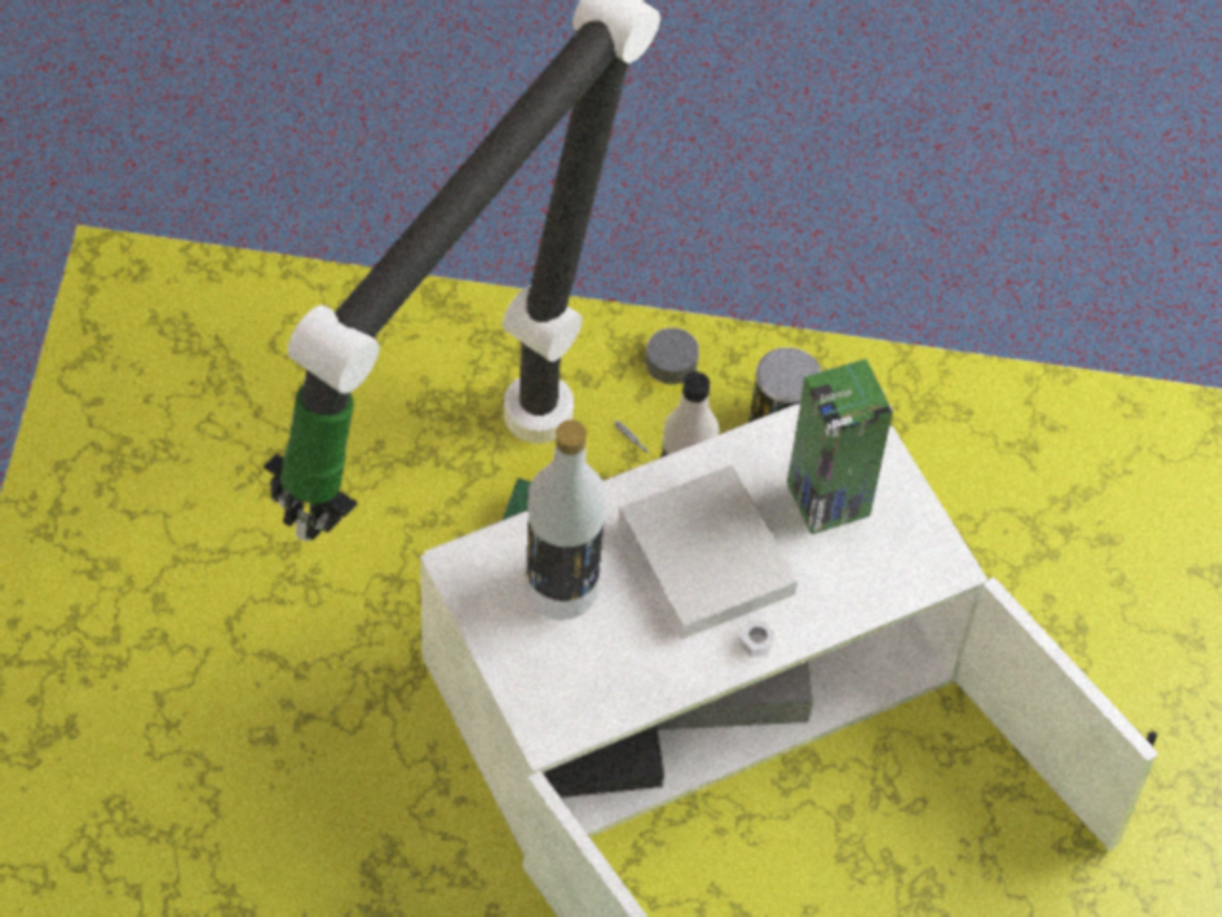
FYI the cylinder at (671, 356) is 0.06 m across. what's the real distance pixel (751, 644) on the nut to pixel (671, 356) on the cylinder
About 0.54 m.
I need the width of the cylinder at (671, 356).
0.06 m.
